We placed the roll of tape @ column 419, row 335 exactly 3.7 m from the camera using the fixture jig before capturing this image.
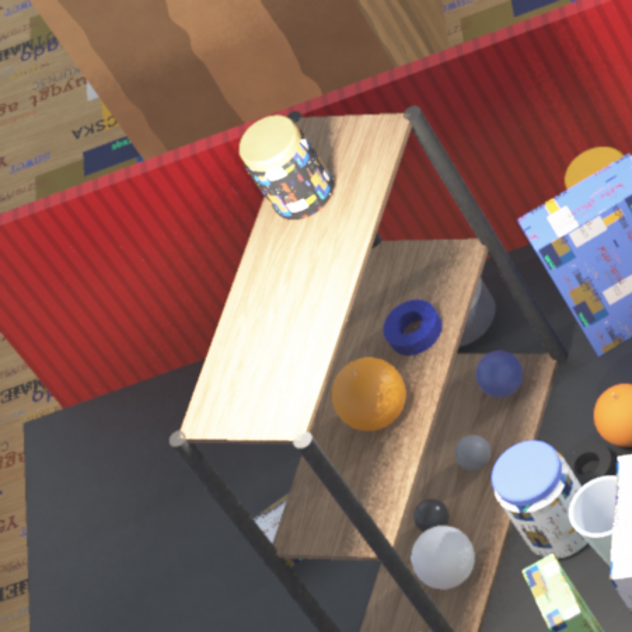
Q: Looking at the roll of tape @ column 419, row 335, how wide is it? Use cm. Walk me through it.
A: Depth ≈ 370.0 cm (as stated)
Edges: (390, 342), (436, 311)
Span in pixels = √((436 − 390)² + (342 − 311)²) = 55 px
Focal length ≈ 3220 px
Physical span = depth × span in pixels ÷ focal length = 370.0 × 55 ÷ 3220 = 6.3 cm
